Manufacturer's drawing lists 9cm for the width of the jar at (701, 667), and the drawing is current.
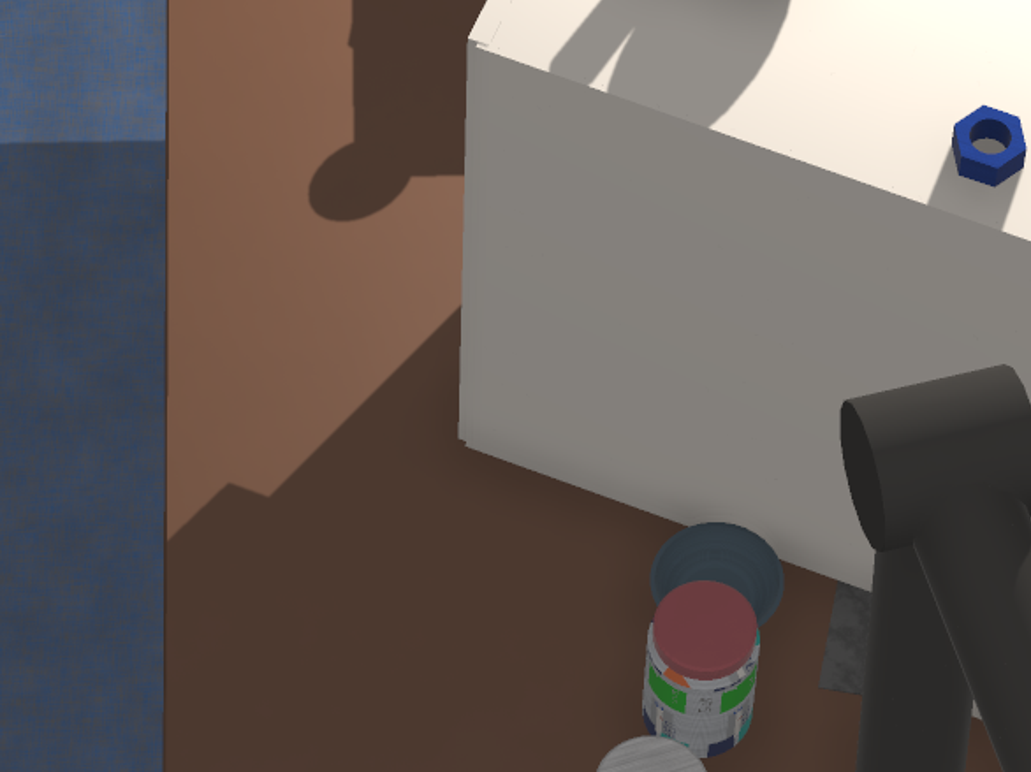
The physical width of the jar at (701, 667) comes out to 9cm.
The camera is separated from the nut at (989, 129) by 449cm.
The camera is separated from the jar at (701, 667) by 472cm.
